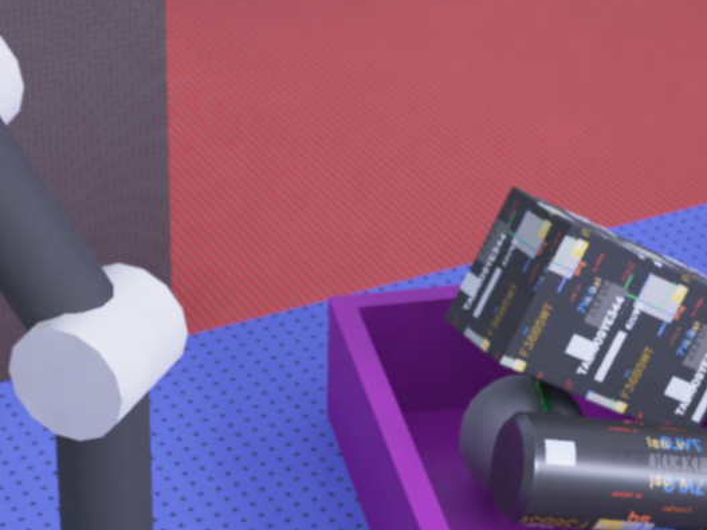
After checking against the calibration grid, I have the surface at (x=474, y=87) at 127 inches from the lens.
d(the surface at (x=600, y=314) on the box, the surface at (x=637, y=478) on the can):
3 inches
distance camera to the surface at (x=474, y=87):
127 inches
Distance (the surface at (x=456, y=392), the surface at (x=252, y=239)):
67 inches
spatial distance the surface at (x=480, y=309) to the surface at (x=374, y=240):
71 inches
